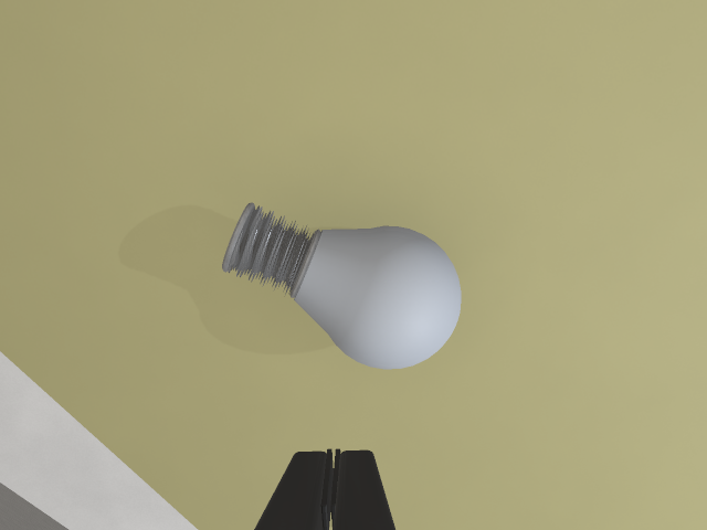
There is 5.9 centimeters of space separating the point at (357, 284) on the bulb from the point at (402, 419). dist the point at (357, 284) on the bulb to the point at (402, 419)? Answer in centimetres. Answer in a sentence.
A string stretched from the point at (357, 284) on the bulb to the point at (402, 419) would measure 5.9 centimeters.
